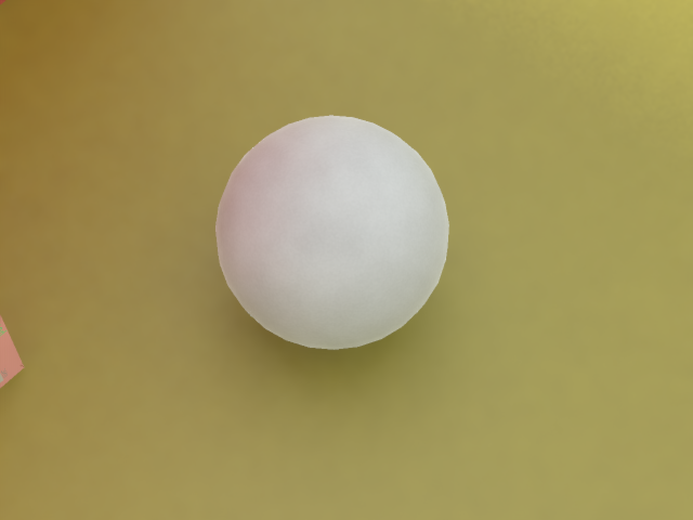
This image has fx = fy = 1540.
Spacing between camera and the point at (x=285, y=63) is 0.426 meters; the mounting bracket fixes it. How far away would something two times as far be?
0.852 meters
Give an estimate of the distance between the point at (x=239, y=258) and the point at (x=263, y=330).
0.04 meters
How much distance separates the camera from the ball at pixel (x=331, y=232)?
0.343 meters
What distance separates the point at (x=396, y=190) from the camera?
0.349 meters
